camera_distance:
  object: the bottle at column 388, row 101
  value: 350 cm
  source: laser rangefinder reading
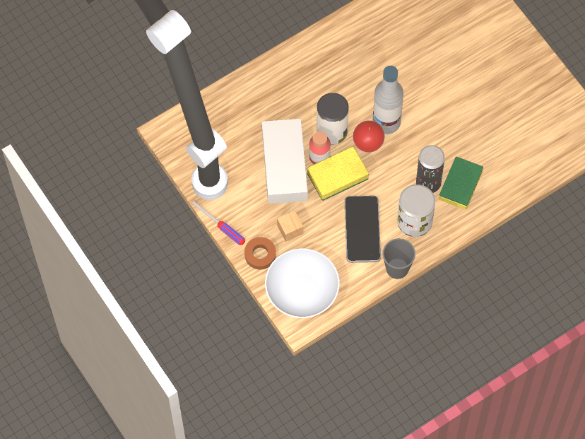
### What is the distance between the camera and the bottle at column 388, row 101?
350 cm.

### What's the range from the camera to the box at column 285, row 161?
355 cm.

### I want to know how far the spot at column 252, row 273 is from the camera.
351 cm.

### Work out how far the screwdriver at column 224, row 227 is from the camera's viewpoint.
353 cm.

